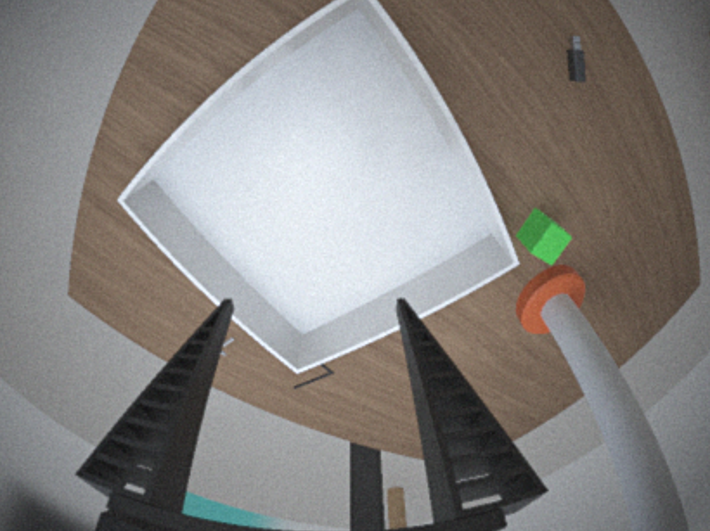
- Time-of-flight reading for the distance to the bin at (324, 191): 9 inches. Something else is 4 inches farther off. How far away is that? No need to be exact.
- That comes to 13 inches.
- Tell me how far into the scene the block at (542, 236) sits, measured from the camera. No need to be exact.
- The camera is 9 inches from the block at (542, 236).
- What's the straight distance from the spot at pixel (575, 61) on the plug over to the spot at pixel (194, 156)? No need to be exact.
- It comes to 12 inches.
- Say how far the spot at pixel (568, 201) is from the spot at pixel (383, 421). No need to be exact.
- It comes to 15 inches.
